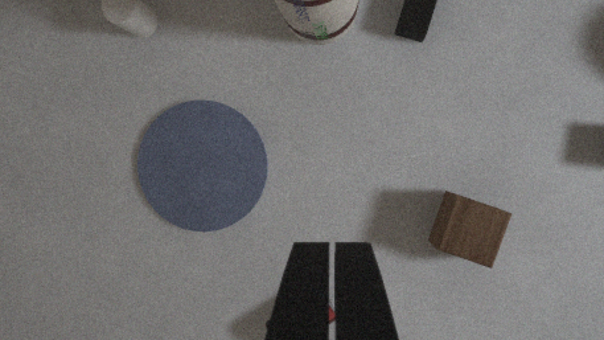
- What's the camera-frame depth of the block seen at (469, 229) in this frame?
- The z-distance from the camera to the block seen at (469, 229) is 12.7 inches.
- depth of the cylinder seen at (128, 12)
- The camera sees the cylinder seen at (128, 12) at a depth of 13.5 inches.
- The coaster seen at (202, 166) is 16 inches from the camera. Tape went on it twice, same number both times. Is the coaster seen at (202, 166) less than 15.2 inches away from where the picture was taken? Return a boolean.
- false
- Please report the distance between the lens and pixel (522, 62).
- The distance from the camera to pixel (522, 62) is 15 inches.
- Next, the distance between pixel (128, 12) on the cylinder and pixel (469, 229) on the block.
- The Euclidean distance from pixel (128, 12) on the cylinder to pixel (469, 229) on the block measures 11.5 inches.
